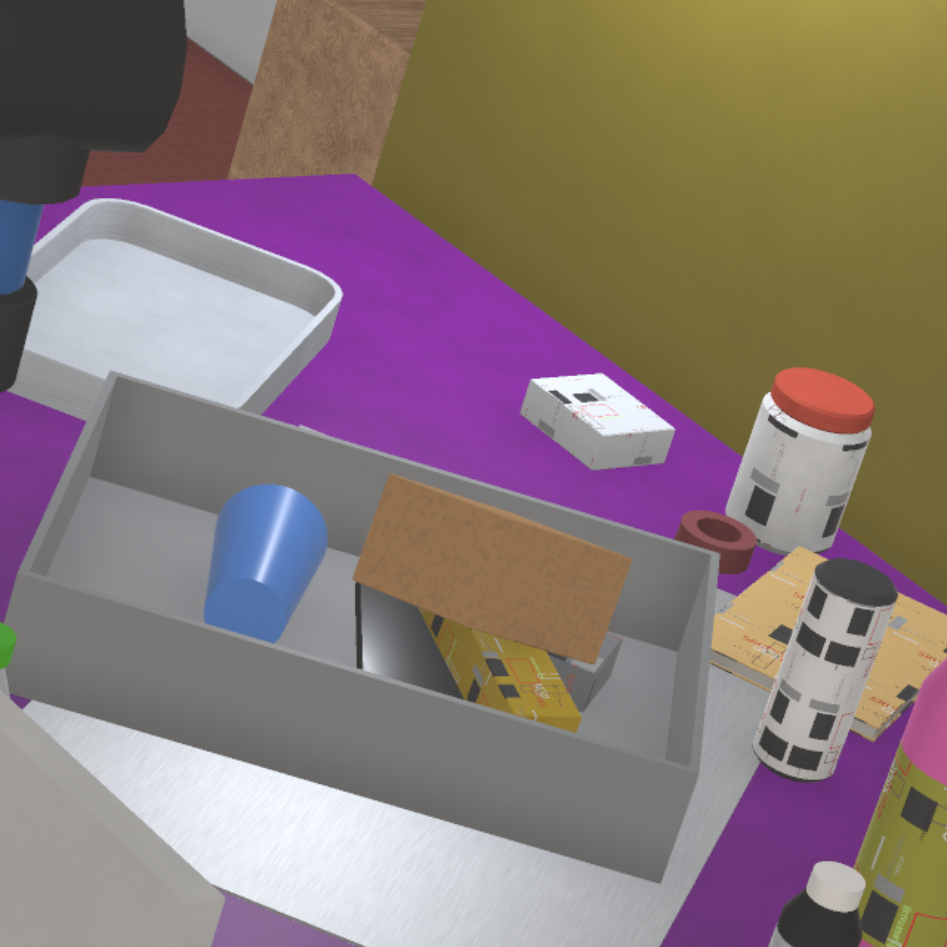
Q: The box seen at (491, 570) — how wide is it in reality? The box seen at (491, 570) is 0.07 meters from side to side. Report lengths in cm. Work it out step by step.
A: Actual span = 7.0 cm (as stated)
No estimate is needed, so the answer is 7.0 cm.
